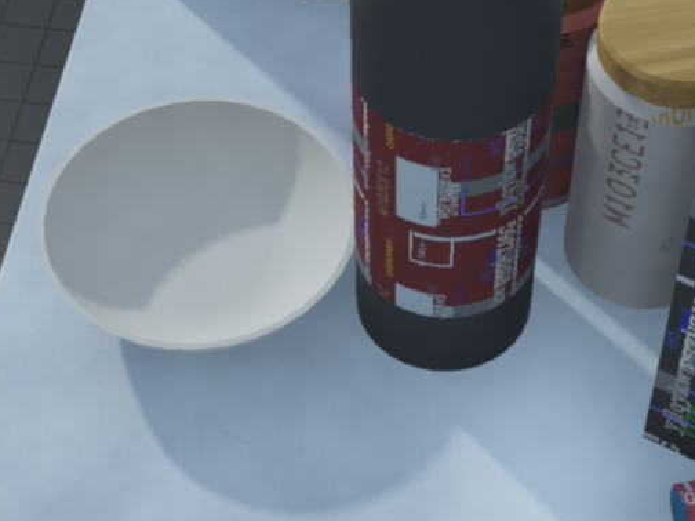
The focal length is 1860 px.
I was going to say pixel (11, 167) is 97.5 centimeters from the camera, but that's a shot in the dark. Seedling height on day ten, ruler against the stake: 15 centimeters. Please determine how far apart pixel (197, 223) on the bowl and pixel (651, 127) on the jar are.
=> 22.4 centimeters
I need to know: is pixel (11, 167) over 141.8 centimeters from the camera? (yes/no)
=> yes
